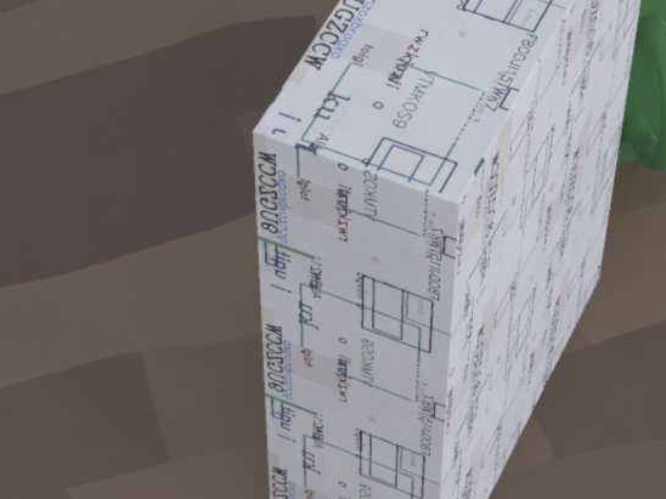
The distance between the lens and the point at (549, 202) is 67.2 cm.
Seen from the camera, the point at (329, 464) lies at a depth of 68.5 cm.
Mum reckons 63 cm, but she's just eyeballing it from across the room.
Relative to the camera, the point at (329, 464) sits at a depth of 68.5 cm.
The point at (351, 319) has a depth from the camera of 62.1 cm.
